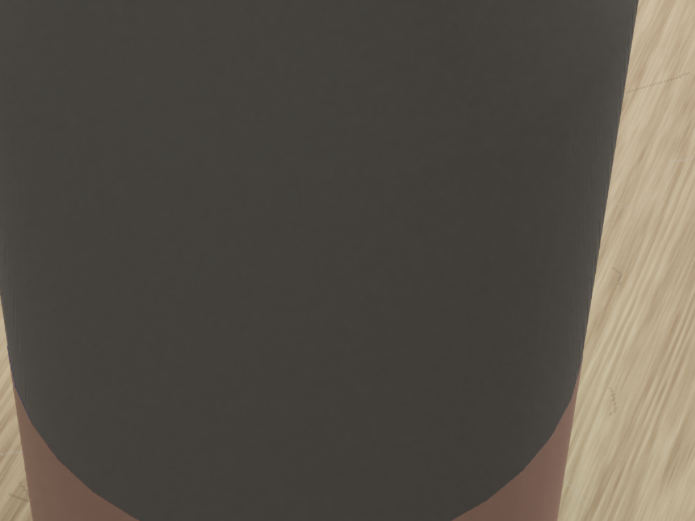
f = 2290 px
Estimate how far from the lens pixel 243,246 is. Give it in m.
0.272 m
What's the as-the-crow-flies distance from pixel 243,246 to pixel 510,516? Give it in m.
0.085 m
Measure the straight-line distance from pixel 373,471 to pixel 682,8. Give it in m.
0.342 m
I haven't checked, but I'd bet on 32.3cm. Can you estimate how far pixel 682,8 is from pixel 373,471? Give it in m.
0.342 m
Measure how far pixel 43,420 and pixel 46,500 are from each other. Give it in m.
0.023 m
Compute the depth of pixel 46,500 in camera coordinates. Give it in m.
0.347 m
